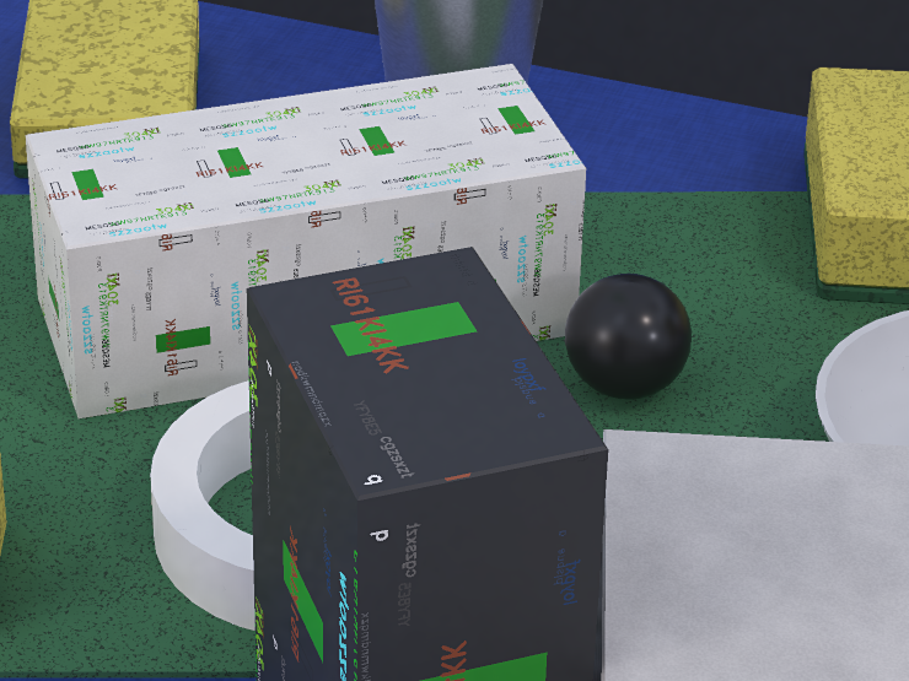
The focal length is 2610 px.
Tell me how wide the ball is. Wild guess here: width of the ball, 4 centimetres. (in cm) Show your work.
Distance from the camera ≈ 87.6 cm
Opposite edges: (565, 336), (690, 336)
Size in the image = 690 - 565 = 125 px
Actual size = distance from the camera · size in the image / focal length = 87.6 · 125 / 2610 = 4.2 cm
